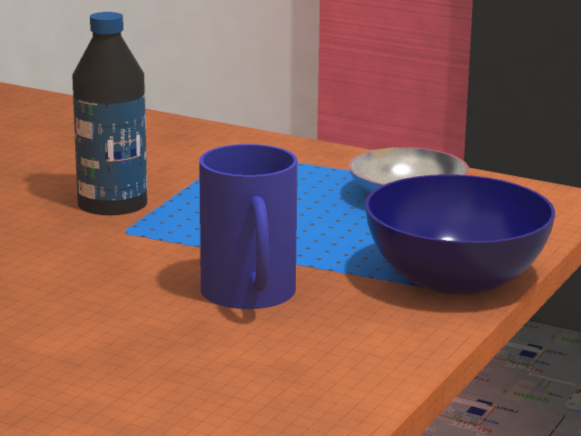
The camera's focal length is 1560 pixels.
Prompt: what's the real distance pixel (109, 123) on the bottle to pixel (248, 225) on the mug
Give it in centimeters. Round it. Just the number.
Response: 24

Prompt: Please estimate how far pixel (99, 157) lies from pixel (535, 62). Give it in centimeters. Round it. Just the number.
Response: 159

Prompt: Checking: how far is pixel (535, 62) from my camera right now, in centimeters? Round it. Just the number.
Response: 287

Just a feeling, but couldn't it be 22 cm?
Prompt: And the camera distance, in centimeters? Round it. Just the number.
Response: 287

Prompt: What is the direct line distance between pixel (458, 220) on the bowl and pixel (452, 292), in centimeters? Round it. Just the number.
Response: 11

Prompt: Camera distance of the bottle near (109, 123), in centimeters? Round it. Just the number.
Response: 141

